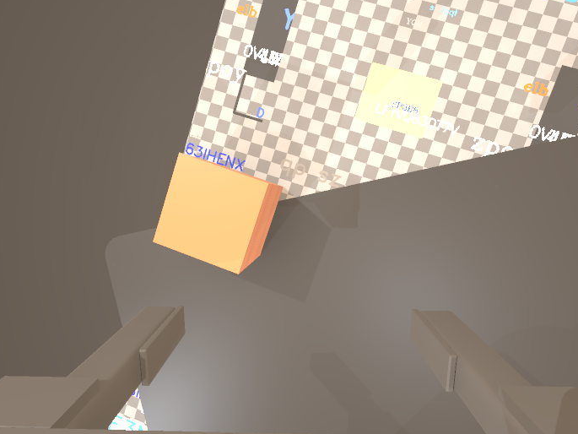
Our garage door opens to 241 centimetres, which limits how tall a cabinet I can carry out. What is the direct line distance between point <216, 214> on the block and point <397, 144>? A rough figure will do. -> 13 centimetres.
